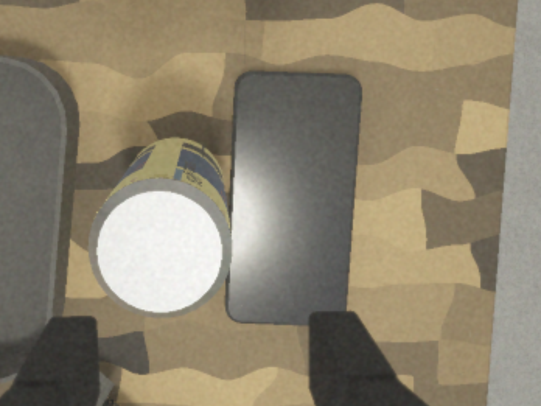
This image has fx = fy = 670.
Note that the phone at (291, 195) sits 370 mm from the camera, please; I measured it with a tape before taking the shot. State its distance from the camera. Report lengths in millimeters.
370 mm.
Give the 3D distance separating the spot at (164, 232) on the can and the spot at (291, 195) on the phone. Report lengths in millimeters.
141 mm.
